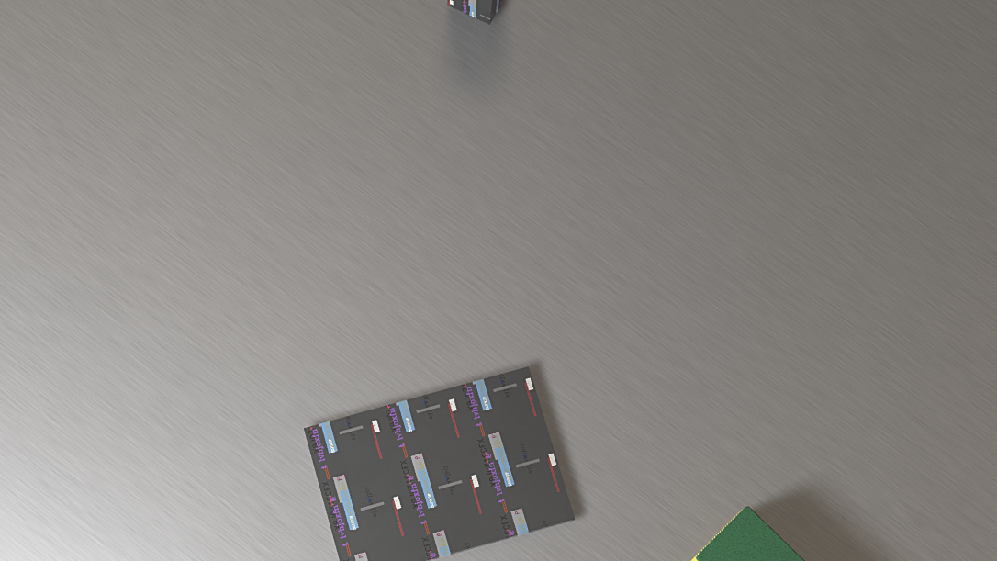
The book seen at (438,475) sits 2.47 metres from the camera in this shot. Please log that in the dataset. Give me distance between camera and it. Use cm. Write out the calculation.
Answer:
Distance from the camera ≈ 247.0 cm (from the question)
So the depth is 247.0 cm.
